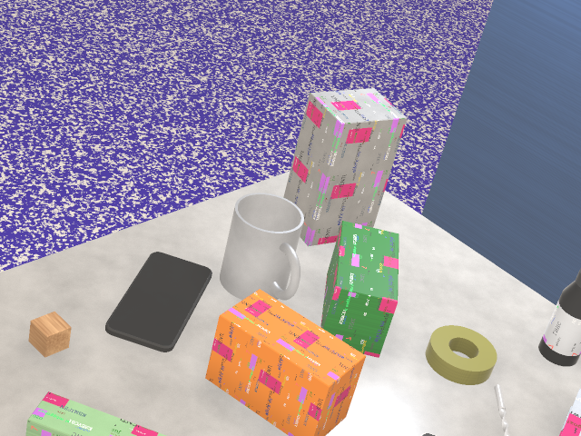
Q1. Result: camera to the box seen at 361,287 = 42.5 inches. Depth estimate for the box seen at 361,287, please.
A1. 42.5 inches, going by the figure you gave.

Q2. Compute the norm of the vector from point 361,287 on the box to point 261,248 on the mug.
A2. Straight line: 4.4 inches.

